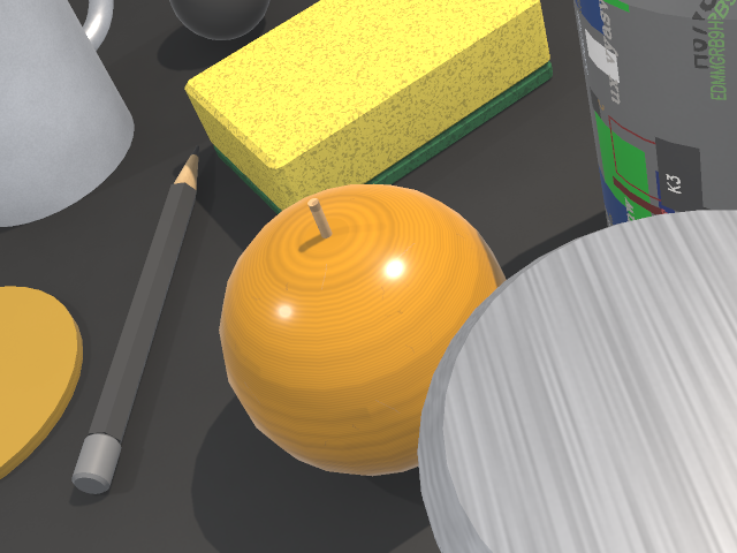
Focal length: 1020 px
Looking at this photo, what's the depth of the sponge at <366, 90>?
323 millimetres

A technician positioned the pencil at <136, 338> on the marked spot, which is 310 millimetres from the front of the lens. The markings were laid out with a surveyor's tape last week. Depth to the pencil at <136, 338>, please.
310 millimetres

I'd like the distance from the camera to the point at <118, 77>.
439 millimetres

